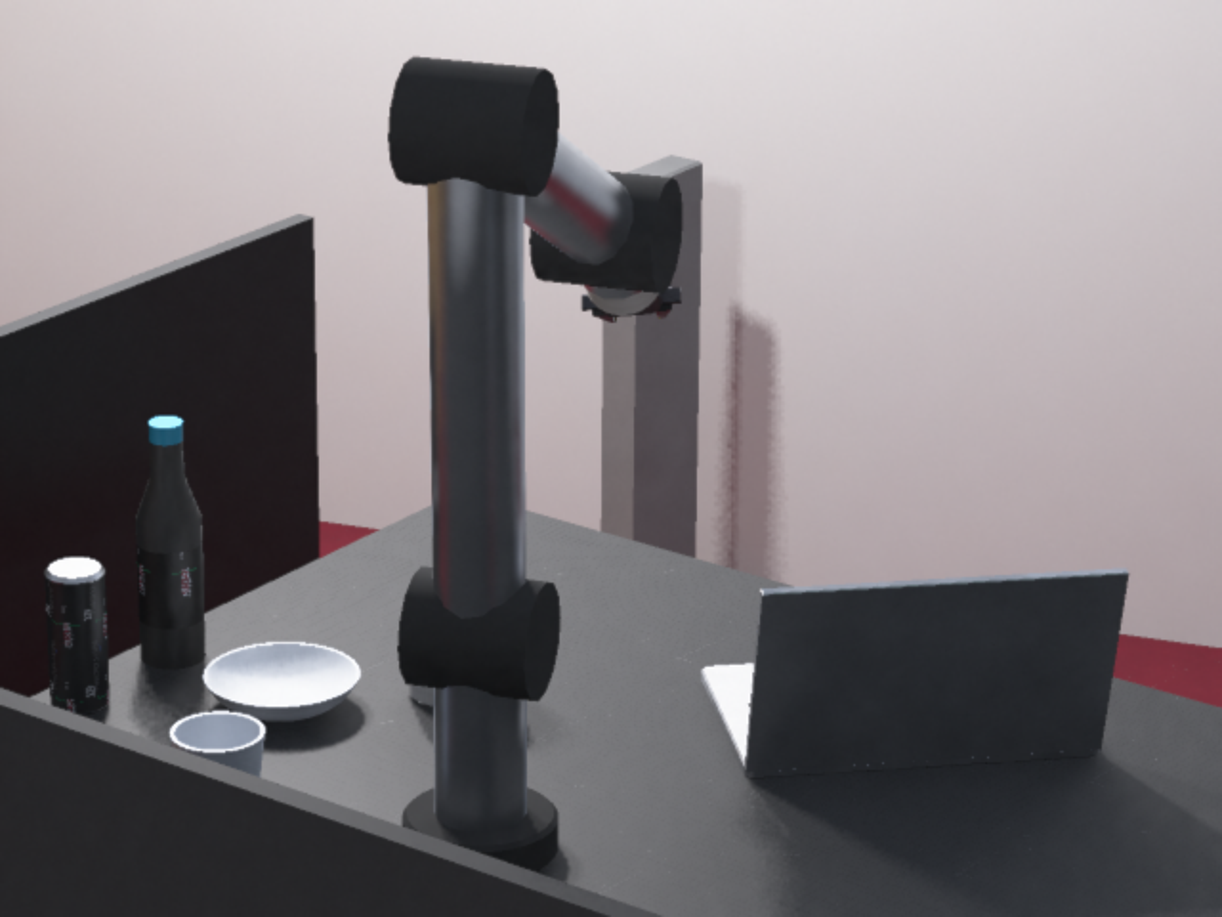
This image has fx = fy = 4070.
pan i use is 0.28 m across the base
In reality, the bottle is 0.06 m wide.
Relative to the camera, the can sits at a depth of 3.6 m.
